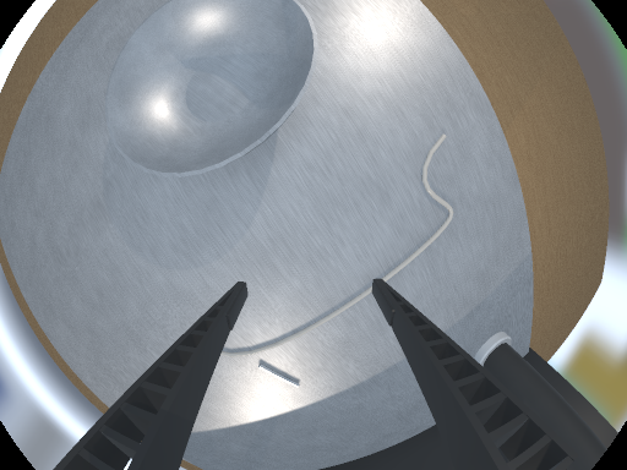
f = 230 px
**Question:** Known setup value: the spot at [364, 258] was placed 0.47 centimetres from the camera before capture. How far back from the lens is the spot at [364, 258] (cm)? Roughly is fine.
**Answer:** That 0.47 centimetres doesn't fit this picture. I'd estimate 23 centimetres.

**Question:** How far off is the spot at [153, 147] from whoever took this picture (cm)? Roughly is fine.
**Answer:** 16 centimetres

